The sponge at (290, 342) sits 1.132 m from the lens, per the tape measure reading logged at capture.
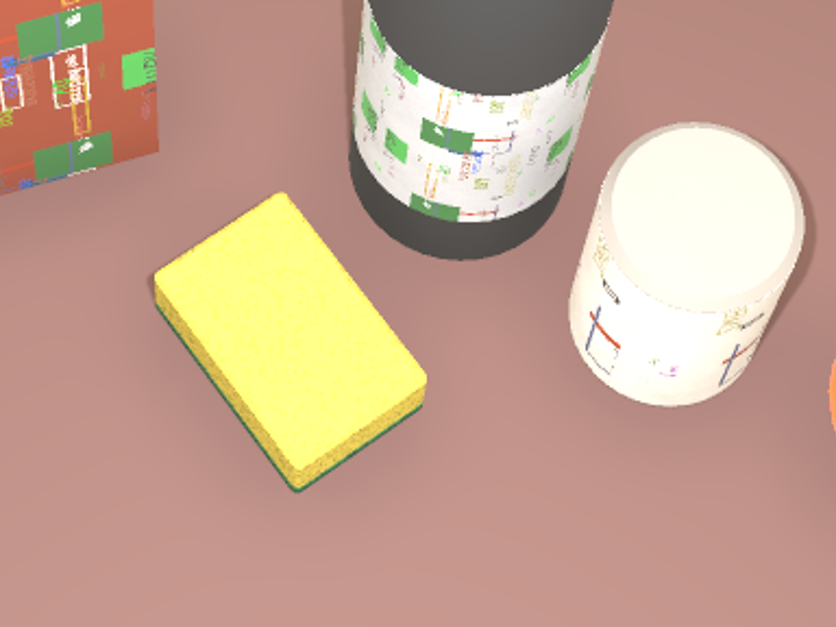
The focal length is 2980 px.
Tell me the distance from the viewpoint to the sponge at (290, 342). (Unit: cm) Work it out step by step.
Distance = 113.2 cm, as given
There's nothing to calculate: the depth is 113.2 cm.
